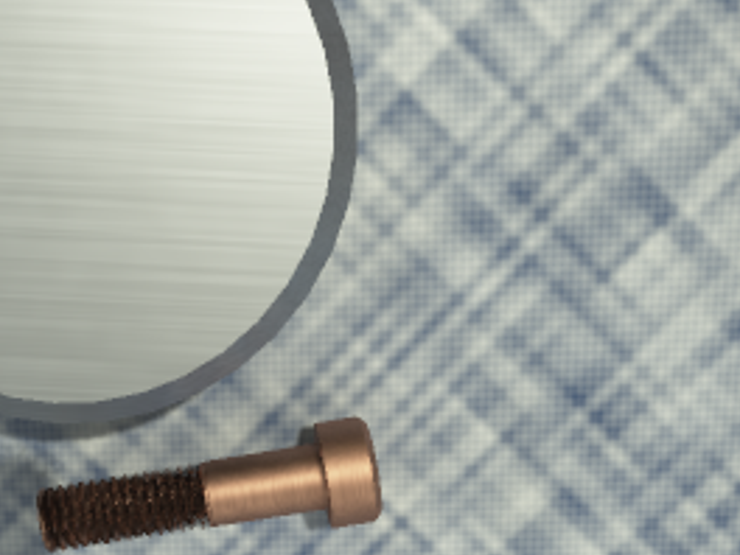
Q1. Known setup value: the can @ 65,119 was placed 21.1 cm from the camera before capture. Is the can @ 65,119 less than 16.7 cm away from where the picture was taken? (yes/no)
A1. No.

